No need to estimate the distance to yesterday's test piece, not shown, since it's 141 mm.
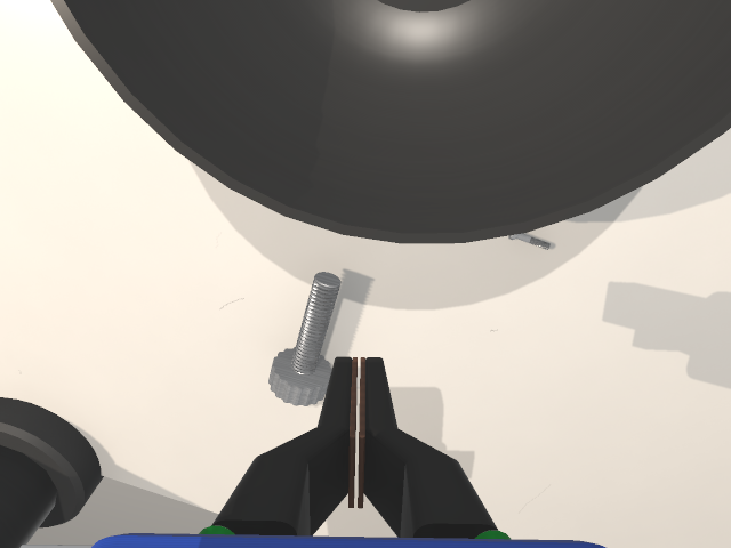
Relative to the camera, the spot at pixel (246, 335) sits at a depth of 245 mm.
